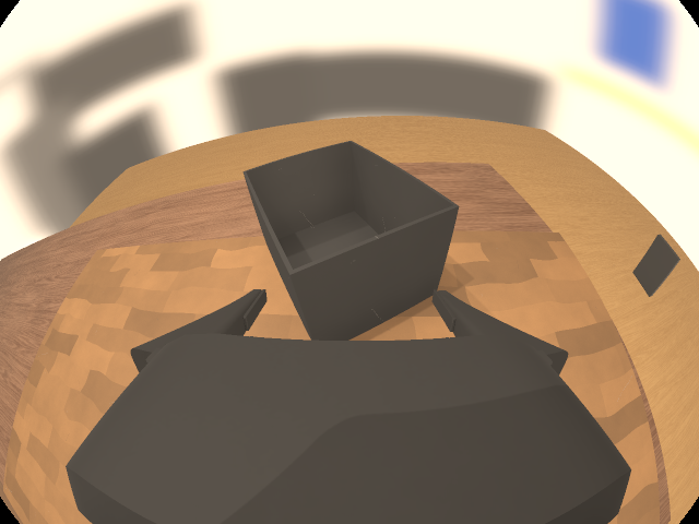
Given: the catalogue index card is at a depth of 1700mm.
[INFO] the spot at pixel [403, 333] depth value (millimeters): 183
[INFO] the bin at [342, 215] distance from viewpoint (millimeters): 284
